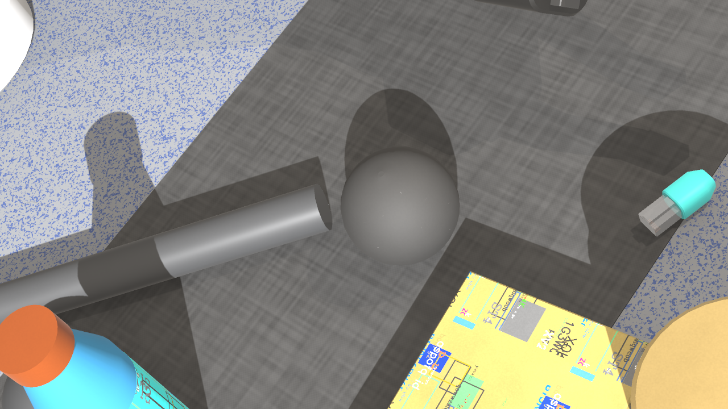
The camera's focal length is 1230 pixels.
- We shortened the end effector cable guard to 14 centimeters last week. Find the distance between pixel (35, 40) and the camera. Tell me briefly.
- Close to 78.5 centimeters.
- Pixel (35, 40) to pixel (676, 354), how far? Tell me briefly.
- Roughly 51.1 centimeters in a straight line.
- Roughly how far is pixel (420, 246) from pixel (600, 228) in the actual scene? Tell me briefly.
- Looks like 8.6 centimeters.
